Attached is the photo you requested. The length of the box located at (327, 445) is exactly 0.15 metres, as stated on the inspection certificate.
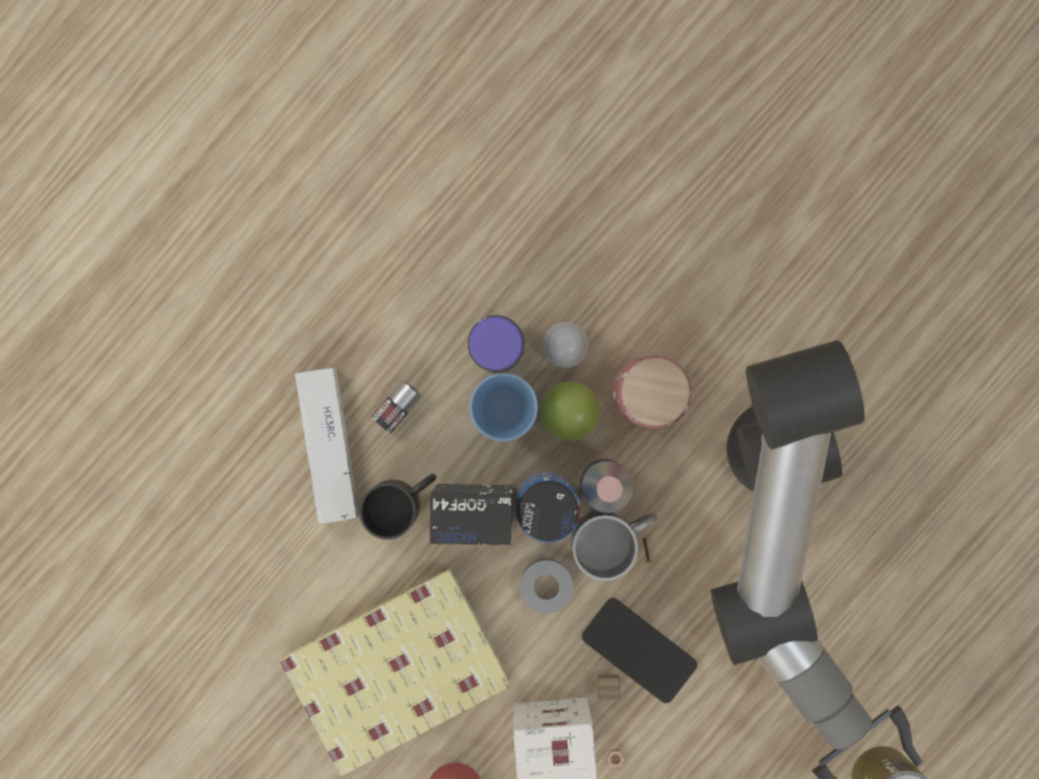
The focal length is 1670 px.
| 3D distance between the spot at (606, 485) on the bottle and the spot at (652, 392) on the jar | 0.1 metres |
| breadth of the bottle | 0.05 metres |
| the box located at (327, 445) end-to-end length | 0.15 metres |
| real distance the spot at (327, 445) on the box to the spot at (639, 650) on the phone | 0.38 metres |
